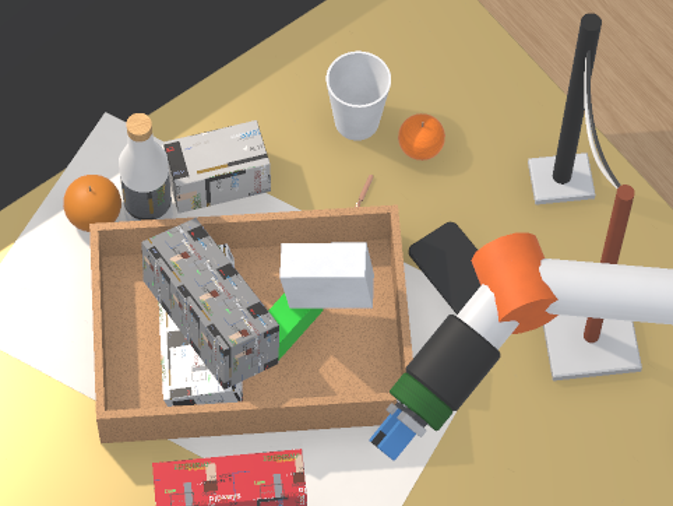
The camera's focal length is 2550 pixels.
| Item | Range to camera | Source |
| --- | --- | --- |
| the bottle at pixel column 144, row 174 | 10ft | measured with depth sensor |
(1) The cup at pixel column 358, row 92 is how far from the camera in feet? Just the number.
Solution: 10.7
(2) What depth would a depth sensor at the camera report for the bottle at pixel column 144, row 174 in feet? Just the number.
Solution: 10
